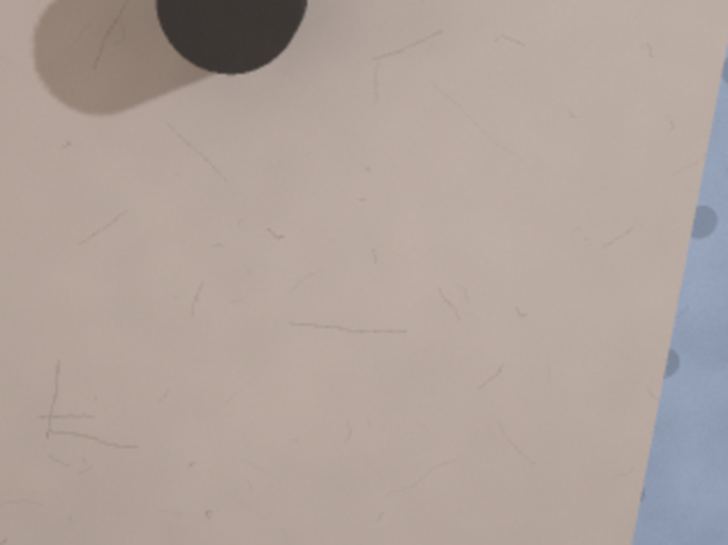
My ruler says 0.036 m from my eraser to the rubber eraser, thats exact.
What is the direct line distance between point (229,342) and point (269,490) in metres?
Estimated: 0.053 m.
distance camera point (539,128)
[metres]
0.296 m from the camera.
